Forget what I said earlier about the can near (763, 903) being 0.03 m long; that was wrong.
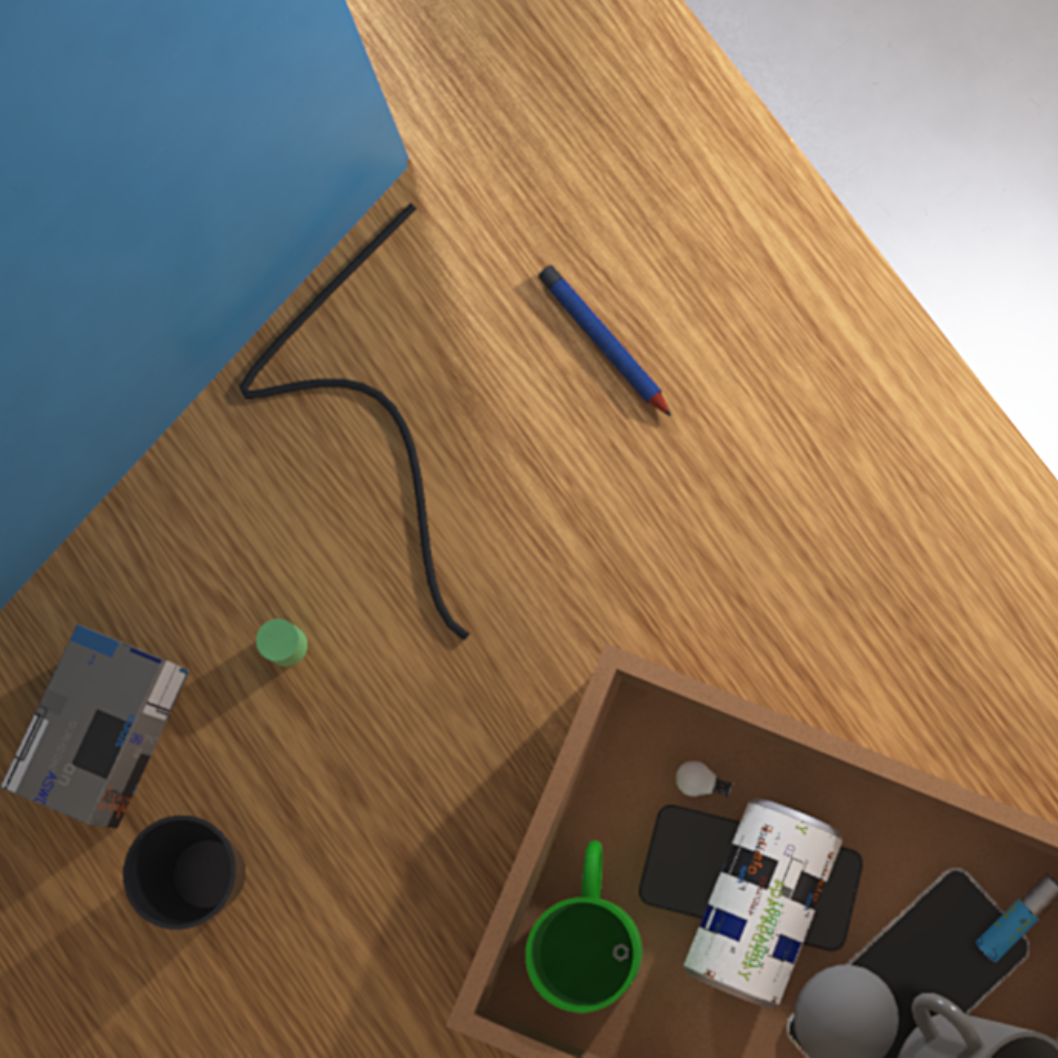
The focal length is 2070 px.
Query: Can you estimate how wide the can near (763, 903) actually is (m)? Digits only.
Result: 0.06
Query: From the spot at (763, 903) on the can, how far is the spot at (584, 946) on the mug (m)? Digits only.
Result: 0.14
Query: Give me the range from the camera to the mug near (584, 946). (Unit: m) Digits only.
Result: 1.37
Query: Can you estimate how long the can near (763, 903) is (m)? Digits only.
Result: 0.12
